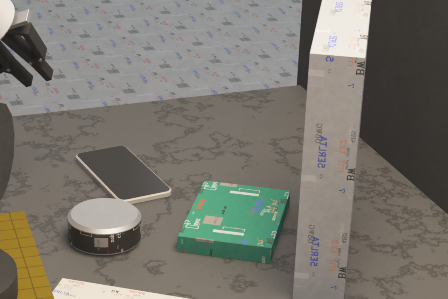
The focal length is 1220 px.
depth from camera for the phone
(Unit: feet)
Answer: 5.1ft
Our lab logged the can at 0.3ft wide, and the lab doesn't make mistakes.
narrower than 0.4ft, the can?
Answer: yep
